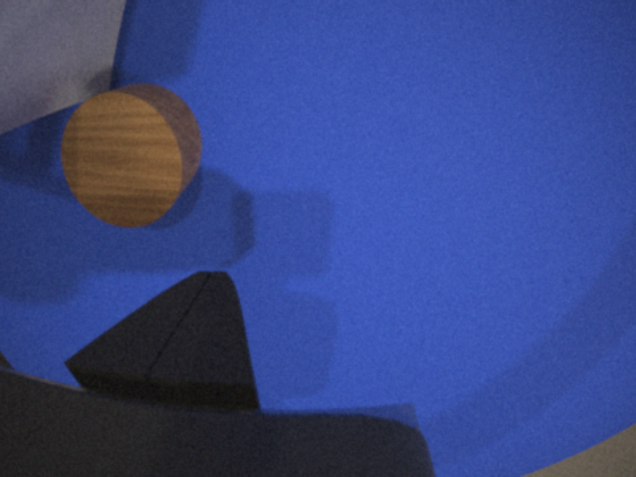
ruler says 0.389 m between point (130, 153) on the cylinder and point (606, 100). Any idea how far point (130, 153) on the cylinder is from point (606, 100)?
0.389 m
